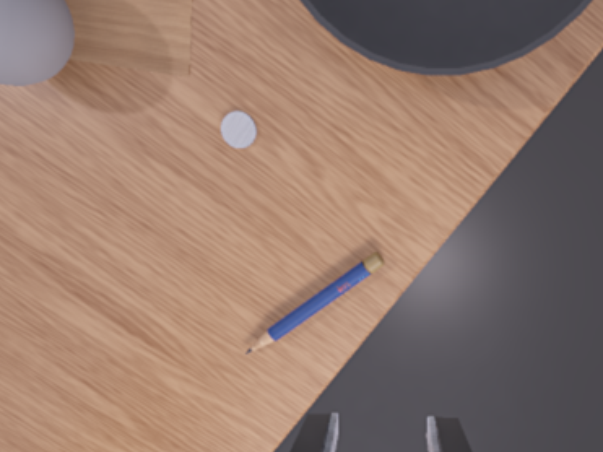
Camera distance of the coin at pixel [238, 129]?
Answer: About 276 mm from the camera.
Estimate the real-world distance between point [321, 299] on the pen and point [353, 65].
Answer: Just about 124 mm.
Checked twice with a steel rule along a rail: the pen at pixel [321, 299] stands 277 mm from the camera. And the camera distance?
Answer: The stated value is 277 mm.
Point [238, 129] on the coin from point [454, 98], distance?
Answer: Straight line: 113 mm.
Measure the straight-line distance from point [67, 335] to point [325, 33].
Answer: Straight line: 232 mm.
